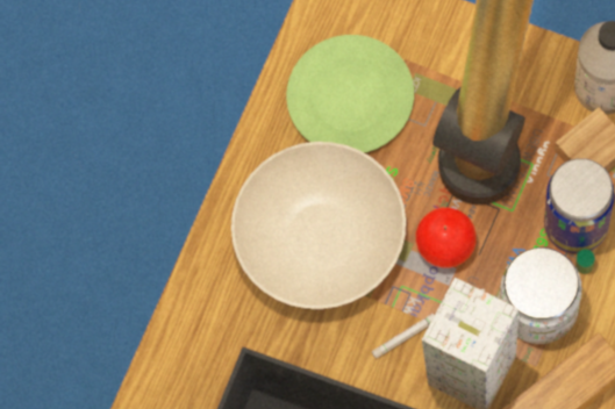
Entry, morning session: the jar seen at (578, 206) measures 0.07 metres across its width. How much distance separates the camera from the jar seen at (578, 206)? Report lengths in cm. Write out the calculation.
Actual size ≈ 7.0 cm (given)
Endpoints: (545, 202), (612, 209)
Size in the image = √((612 - 545)² + (209 - 202)²) = 67 px
Focal length ≈ 2010 px
Distance = focal length × actual size / size in the image = 2010 × 7.0 / 67 = 210.0 cm
